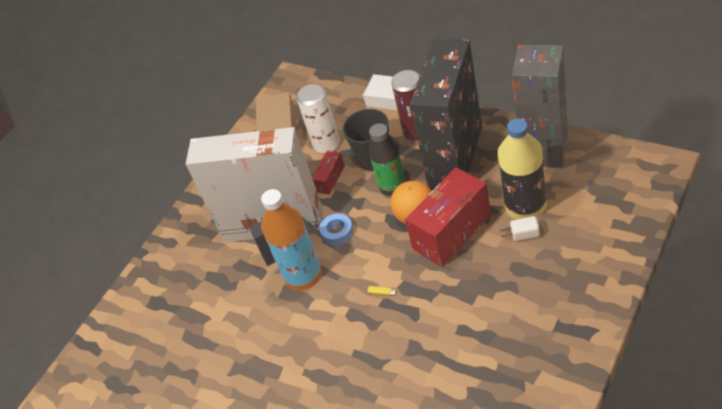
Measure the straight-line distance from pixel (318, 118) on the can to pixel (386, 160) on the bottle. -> It's about 0.6 ft.
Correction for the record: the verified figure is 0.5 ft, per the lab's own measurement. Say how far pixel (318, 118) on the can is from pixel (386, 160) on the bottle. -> You said it's 0.5 ft.
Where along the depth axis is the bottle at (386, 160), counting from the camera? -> 4.8 ft from the camera.
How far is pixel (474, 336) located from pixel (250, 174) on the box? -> It comes to 1.3 ft.
